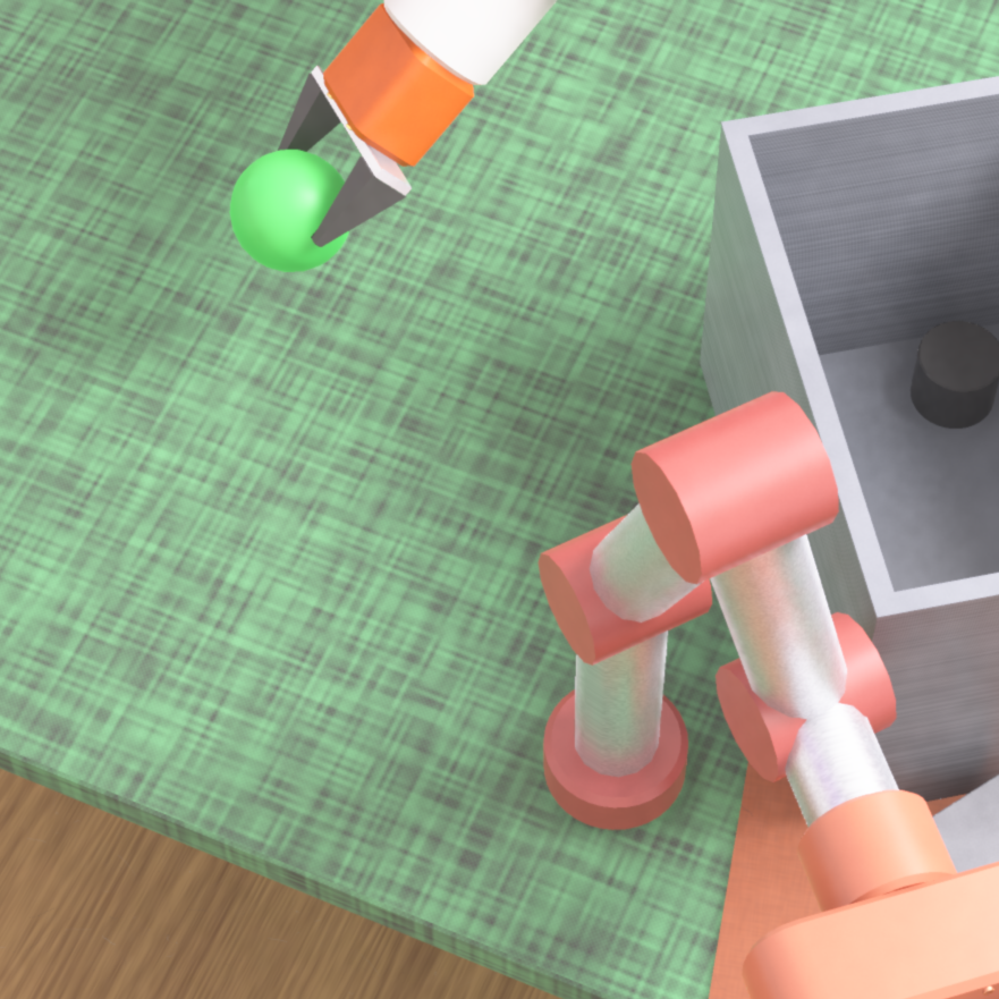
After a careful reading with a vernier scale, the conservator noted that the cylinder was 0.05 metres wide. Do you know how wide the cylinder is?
0.05 metres
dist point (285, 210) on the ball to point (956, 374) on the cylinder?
0.41 metres
